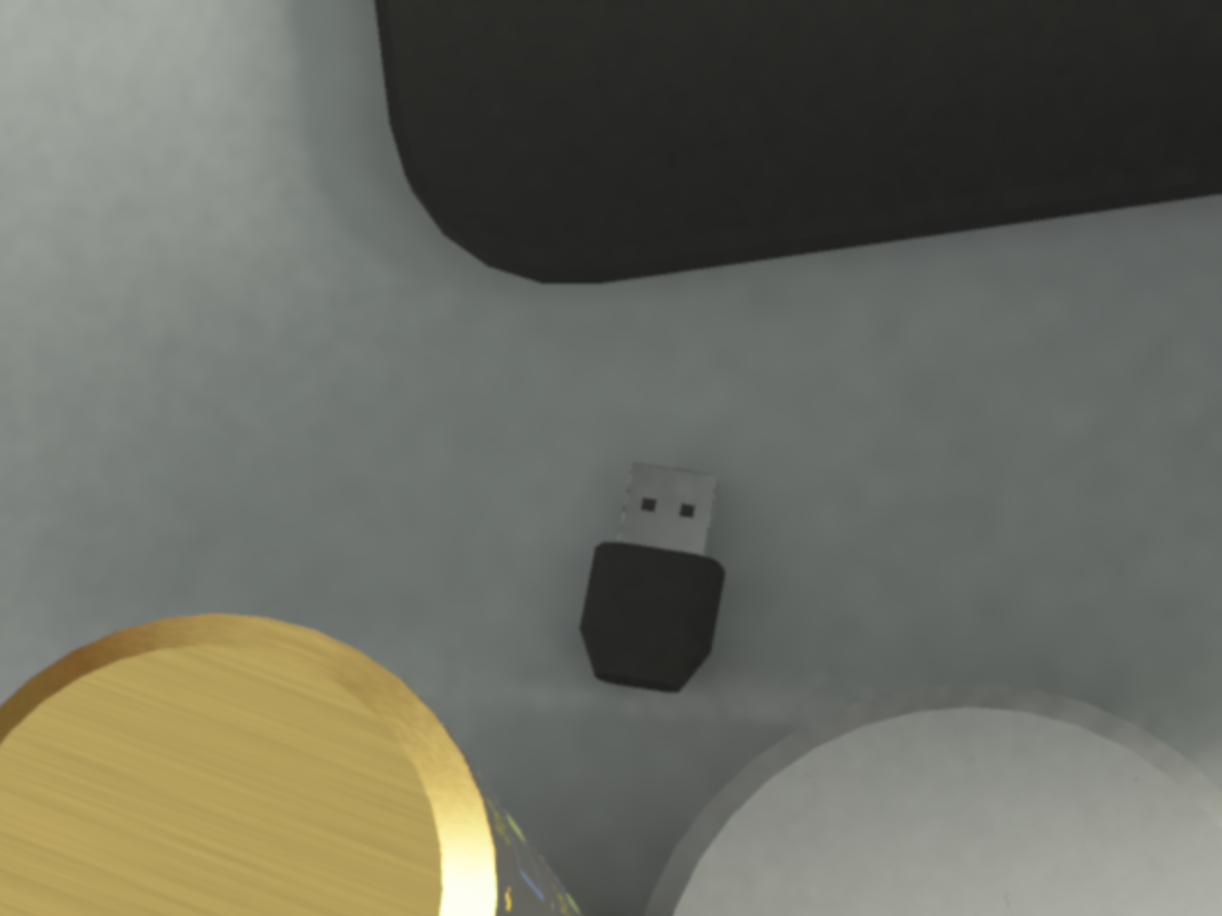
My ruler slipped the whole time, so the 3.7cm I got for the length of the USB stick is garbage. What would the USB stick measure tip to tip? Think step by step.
Distance ≈ 40.9 cm
Endpoints: (636, 686), (676, 468)
Size in pixels = √((676 - 636)² + (686 - 468)²) = 222 px
Focal length ≈ 3040 px
Actual size = distance · size in pixels / focal length = 40.9 · 222 / 3040 = 3.0 cm
